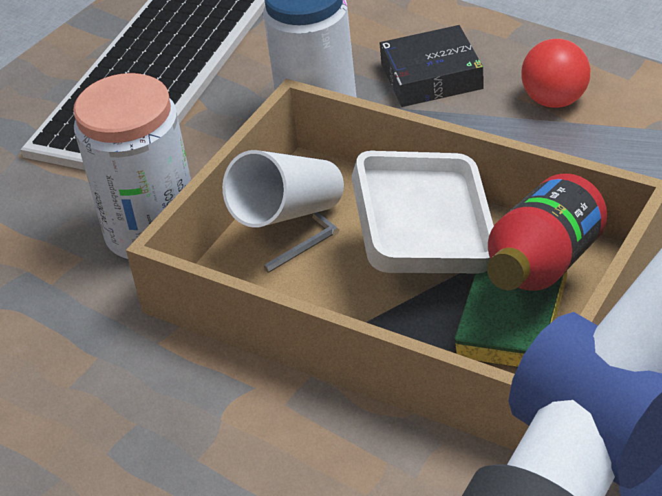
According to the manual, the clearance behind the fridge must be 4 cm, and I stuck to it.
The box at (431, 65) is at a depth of 140.7 cm.
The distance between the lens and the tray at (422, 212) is 119.9 cm.
